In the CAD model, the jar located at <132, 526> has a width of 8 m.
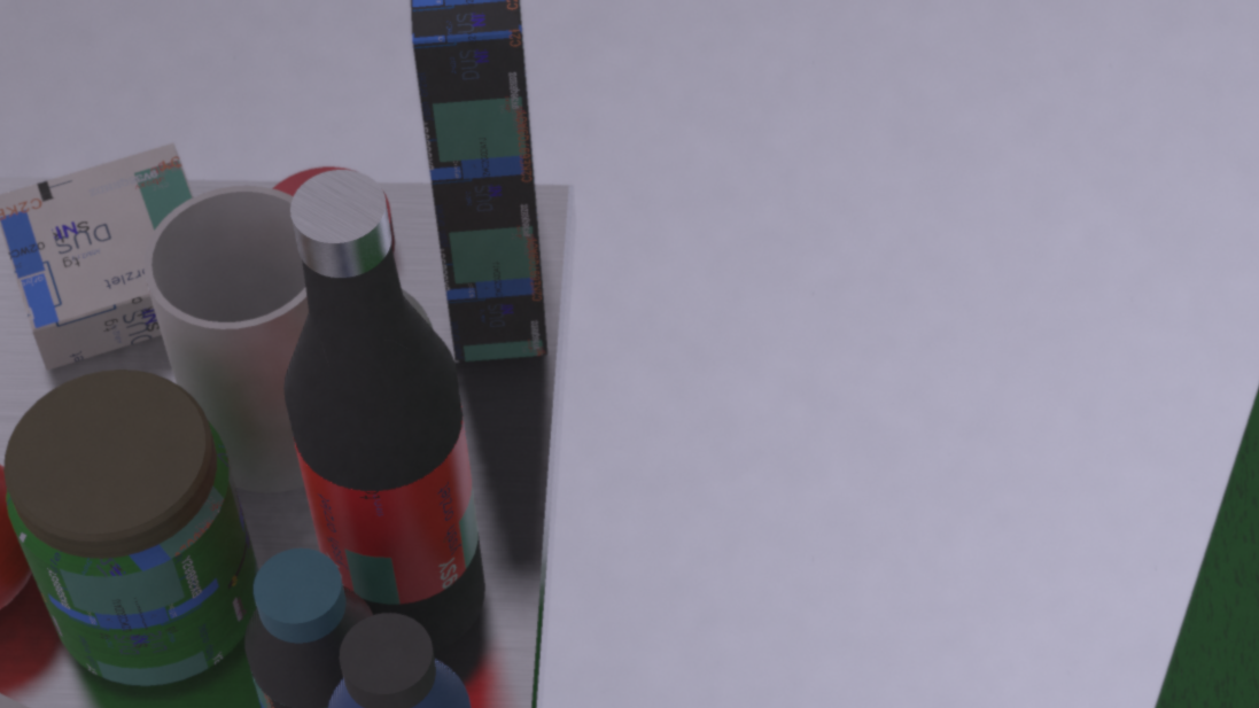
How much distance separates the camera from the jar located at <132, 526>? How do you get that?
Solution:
8 m can't be right, so I'll go by the picture.
Actual size ~ 7.9 cm
Endpoints: (31, 568), (235, 486)
Size in pixels = sqrt((235 - 31)**2 + (568 - 486)**2) = 220 px
Focal length ~ 2460 px
Distance = focal length * actual size / size in pixels = 2460 * 7.9 / 220 = 88.3 cm
